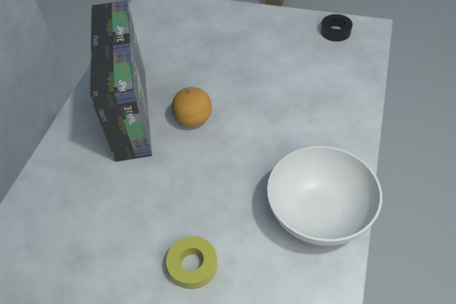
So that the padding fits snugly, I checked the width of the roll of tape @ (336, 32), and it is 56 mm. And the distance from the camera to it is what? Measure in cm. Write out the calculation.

Physical size ≈ 5.6 cm, as given
Endpoints: (321, 25), (351, 29)
Size in pixels = √((351 - 321)² + (29 - 25)²) = 30 px
Focal length ≈ 480 px
Depth = focal length × physical size / size in pixels = 480 × 5.6 / 30 = 89.6 cm
